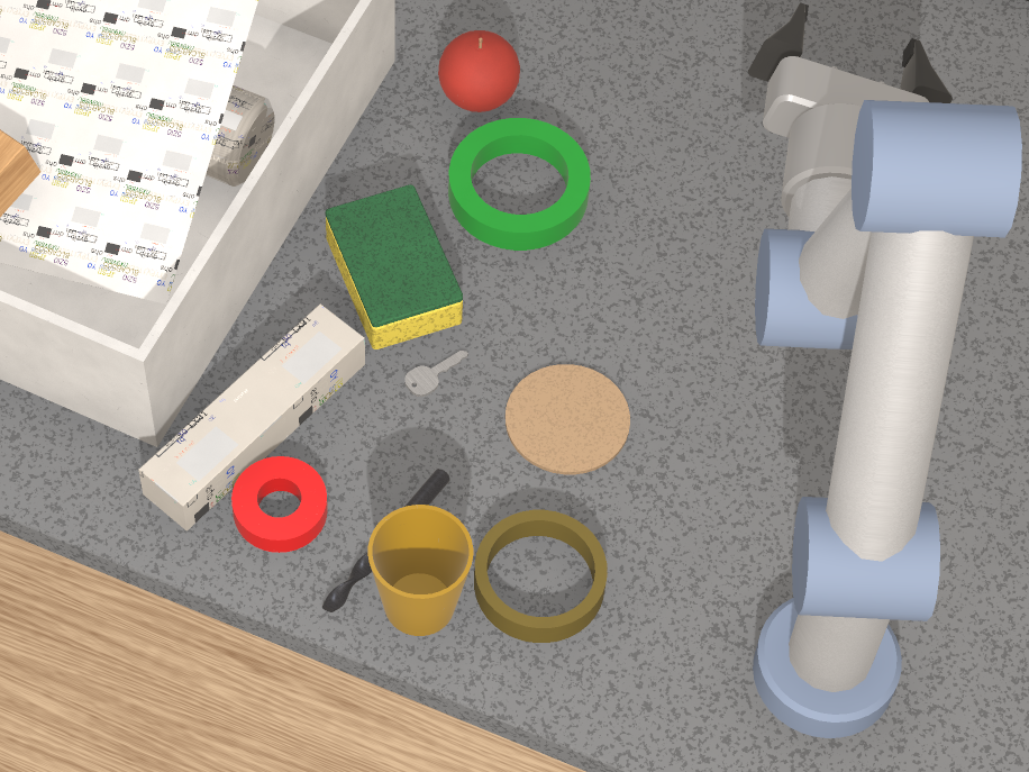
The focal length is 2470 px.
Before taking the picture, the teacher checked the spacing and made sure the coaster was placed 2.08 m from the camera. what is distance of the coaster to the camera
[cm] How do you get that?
Depth = 208.0 cm (from the question)
No estimate is needed, so the answer is 208.0 cm.
